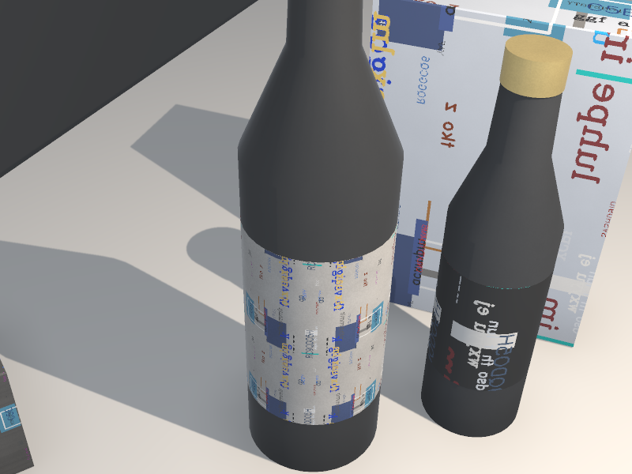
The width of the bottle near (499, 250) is 5.8 centimeters.
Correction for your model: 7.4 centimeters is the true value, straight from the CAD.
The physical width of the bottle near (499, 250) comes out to 7.4 centimeters.
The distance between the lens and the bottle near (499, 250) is 51.2 centimeters.
